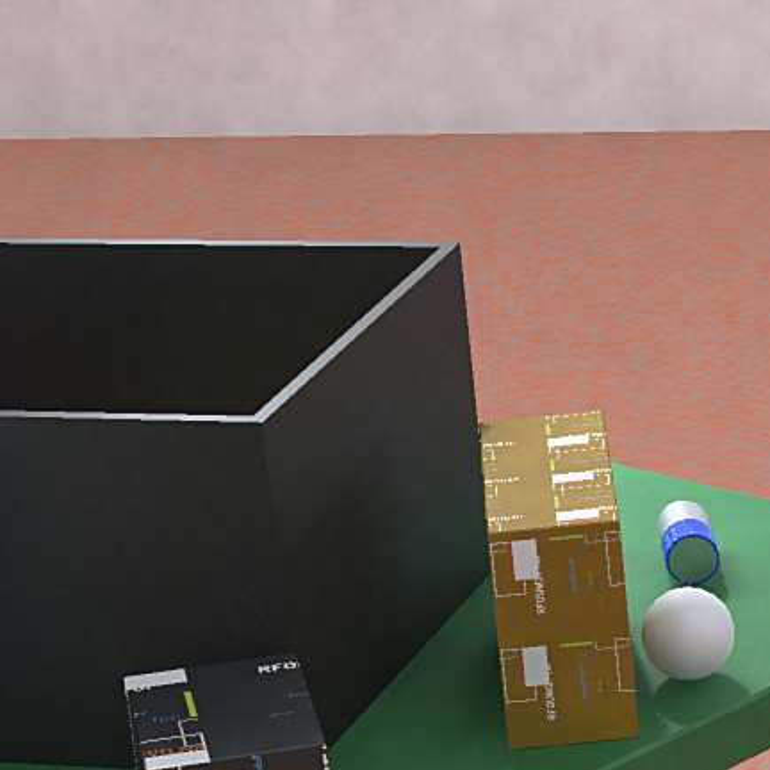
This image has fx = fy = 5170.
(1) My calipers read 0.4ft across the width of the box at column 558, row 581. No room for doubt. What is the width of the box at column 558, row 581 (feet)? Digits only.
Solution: 0.4
